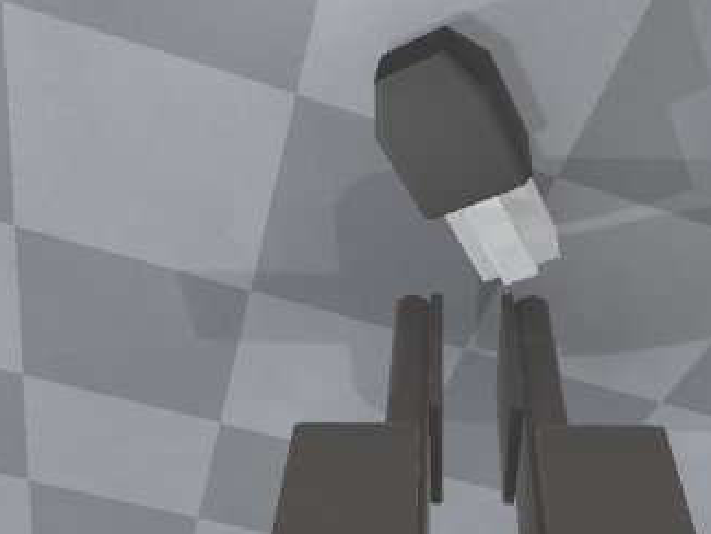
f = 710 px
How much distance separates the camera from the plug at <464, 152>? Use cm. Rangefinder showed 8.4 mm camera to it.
8.4 mm can't be right. It looks like about 8.4 cm.
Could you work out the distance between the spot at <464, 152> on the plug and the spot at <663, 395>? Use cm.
My estimate is 7.1 cm.
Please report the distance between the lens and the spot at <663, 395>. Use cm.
12.6 cm, roughly.
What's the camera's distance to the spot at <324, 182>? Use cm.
The camera is 10.6 cm from the spot at <324, 182>.
